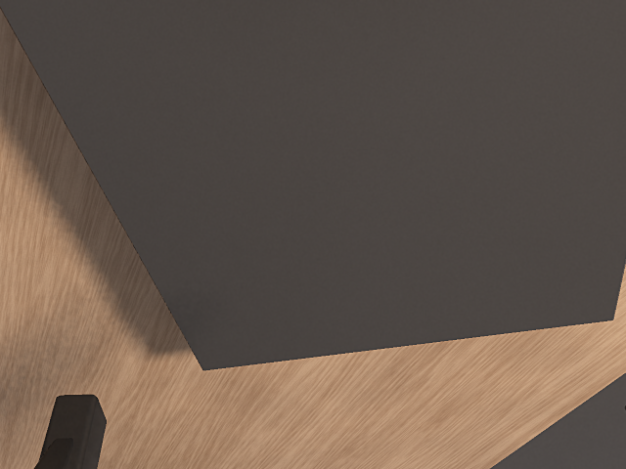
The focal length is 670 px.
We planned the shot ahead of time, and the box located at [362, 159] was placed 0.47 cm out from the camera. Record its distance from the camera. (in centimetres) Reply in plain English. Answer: Roughly 21.2 cm. The 0.47 cm figure must have the wrong number or unit.
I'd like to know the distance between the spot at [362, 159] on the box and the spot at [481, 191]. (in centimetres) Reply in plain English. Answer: I get 4.3 cm.
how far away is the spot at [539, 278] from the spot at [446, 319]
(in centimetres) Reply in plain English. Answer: That's roughly 4 cm.
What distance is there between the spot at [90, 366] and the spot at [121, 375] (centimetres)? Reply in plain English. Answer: Roughly 1.7 cm.
